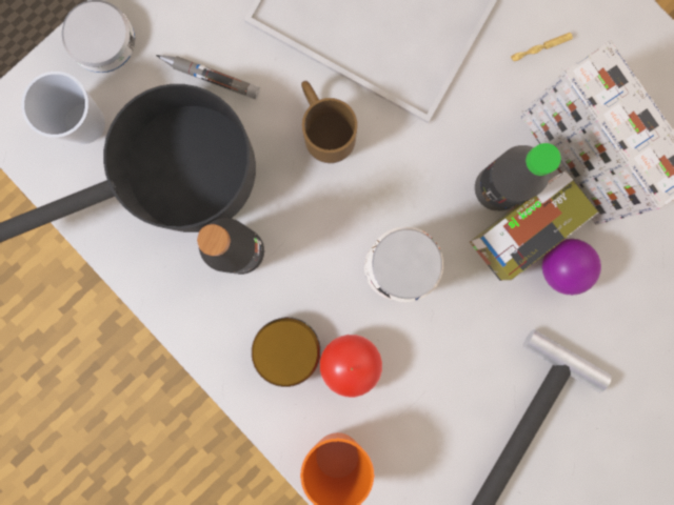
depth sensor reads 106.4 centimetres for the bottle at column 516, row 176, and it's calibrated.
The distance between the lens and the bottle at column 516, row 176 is 106.4 centimetres.
